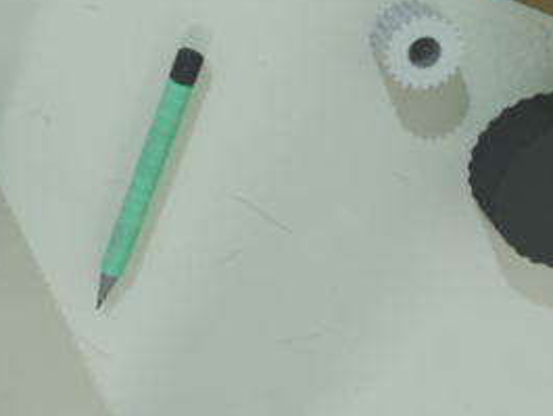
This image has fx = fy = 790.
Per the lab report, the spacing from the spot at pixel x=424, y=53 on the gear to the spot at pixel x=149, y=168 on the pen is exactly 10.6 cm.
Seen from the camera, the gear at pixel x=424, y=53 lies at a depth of 28.3 cm.
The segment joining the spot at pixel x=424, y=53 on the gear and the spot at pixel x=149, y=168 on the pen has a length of 10.6 cm.
